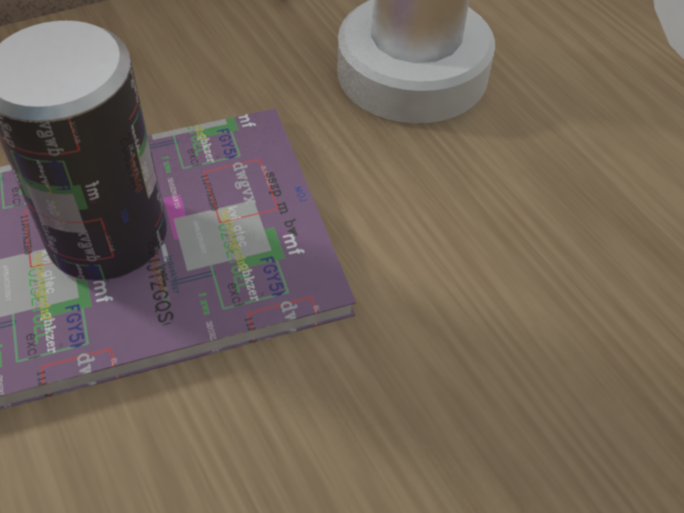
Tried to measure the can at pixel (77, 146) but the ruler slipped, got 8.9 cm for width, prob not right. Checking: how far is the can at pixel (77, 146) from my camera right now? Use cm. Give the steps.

Real size ~ 6.4 cm
Opposite edges: (15, 177), (144, 122)
Size in the image = sqrt((144 - 15)**2 + (177 - 122)**2) = 140 px
Focal length ~ 810 px
Depth = focal length * real size / size in the image = 810 * 6.4 / 140 = 37.0 cm
